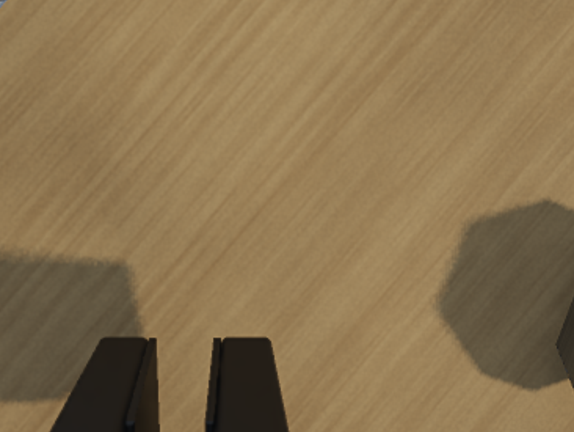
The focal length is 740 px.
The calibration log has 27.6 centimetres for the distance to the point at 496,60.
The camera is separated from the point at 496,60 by 27.6 centimetres.
